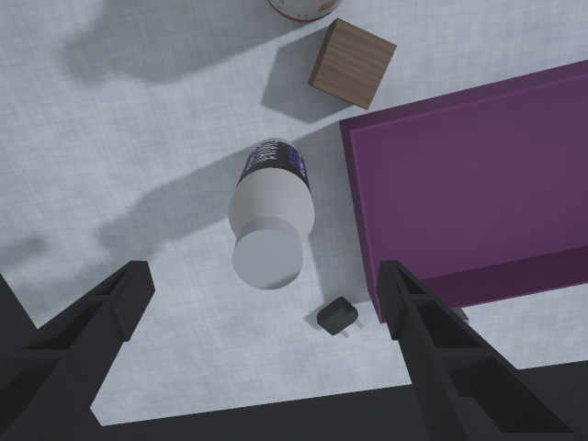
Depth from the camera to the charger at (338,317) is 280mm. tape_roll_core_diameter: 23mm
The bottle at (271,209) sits 132mm from the camera.
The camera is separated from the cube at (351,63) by 179mm.
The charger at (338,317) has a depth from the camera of 280mm.
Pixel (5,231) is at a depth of 255mm.
